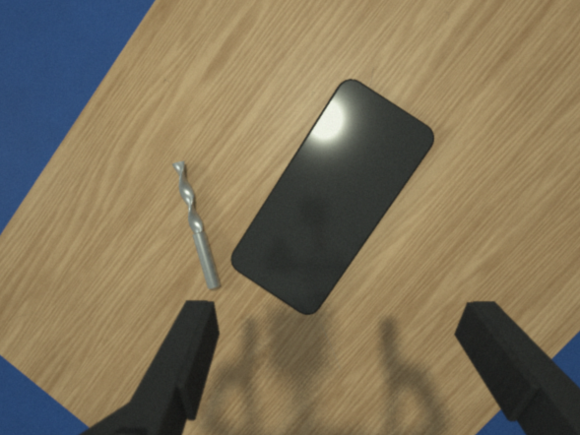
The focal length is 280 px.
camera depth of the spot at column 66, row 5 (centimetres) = 22
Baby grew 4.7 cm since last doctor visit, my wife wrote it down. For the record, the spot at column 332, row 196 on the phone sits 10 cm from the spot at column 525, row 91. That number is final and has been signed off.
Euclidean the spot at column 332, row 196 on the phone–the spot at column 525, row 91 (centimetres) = 10
